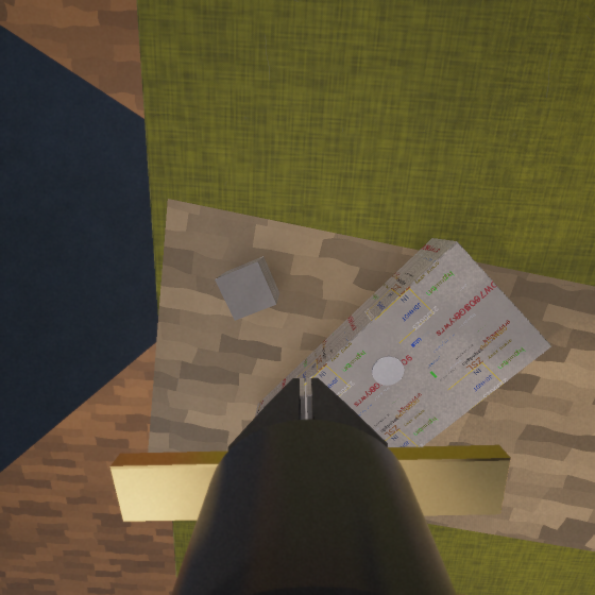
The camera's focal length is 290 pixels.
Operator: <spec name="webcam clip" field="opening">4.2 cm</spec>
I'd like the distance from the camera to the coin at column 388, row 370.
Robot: 20.4 cm
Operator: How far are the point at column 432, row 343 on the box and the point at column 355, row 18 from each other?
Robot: 21.9 cm
